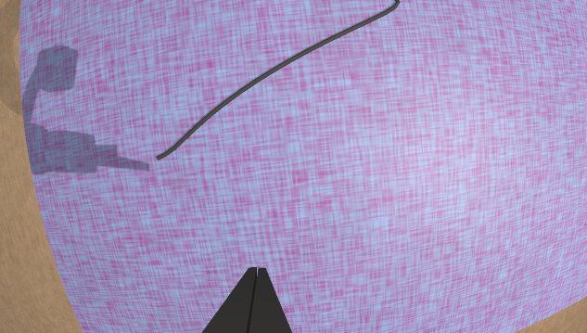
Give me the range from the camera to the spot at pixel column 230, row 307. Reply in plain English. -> Depth: 4.1 inches.
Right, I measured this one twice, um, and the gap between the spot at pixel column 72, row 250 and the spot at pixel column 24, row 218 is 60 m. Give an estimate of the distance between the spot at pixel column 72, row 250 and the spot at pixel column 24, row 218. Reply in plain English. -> Roughly 60.3 inches. The 60 m figure must have the wrong number or unit.
